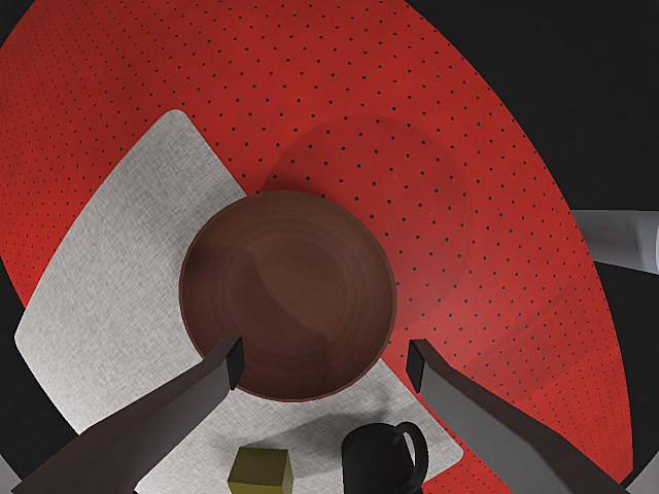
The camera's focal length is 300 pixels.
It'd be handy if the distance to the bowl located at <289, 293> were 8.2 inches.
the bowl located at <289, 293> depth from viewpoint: 9.1 inches
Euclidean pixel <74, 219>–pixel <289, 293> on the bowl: 9.5 inches
